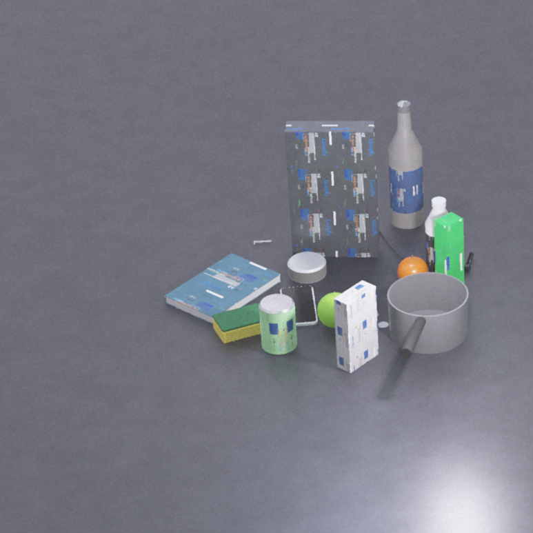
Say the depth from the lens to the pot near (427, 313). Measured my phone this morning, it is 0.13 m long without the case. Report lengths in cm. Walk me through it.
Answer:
Physical size ~ 16.3 cm
Edge pixels: (389, 317), (467, 311)
Size in pixels = sqrt((467 - 389)**2 + (317 - 311)**2) = 78 px
Focal length ~ 2170 px
Distance from the camera = focal length * physical size / size in pixels = 2170 * 16.3 / 78 = 453.5 cm
